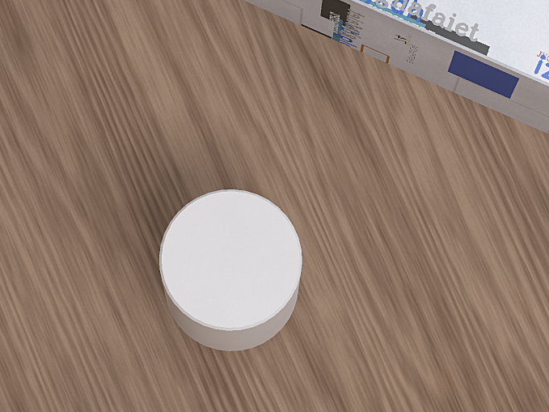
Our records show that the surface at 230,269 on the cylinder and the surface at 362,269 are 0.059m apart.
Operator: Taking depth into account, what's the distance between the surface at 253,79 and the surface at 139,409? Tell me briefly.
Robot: Straight line: 0.102m.
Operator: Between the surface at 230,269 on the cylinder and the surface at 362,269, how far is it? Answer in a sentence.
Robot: I get 0.059m.
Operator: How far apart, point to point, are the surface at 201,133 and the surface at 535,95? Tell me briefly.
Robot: Straight line: 0.1m.
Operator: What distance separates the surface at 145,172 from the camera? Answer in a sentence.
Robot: The depth is 0.704m.
